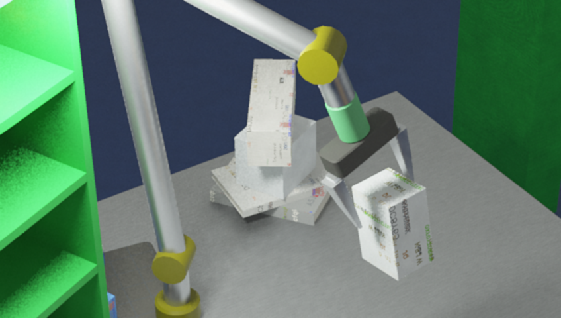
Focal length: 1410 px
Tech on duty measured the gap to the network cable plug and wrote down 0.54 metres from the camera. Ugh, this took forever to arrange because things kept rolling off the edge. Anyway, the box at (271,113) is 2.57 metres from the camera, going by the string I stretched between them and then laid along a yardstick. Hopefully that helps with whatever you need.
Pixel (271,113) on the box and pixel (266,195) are 0.19 metres apart.
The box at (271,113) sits 2.57 metres from the camera.
